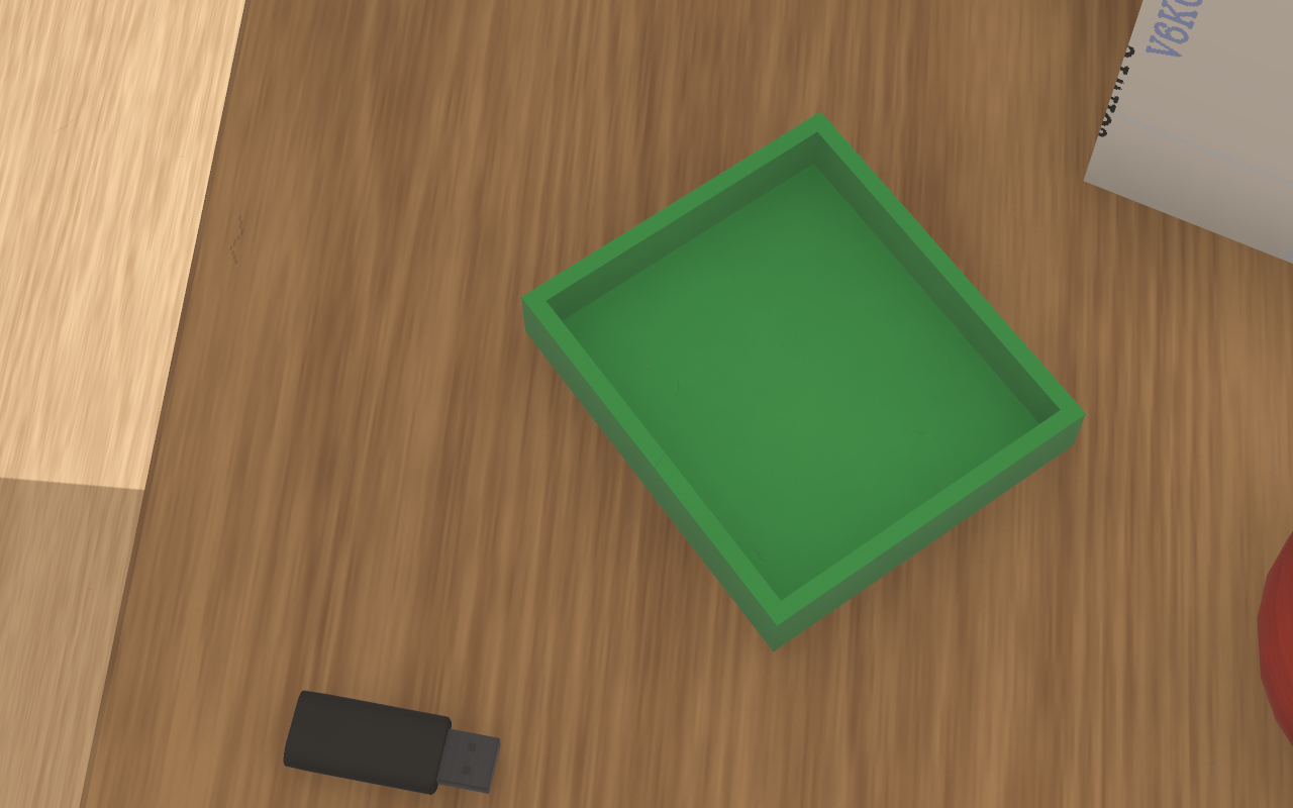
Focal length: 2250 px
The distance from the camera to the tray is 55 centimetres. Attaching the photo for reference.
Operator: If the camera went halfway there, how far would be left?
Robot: 27.5 centimetres
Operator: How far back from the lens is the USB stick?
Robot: about 50.5 centimetres
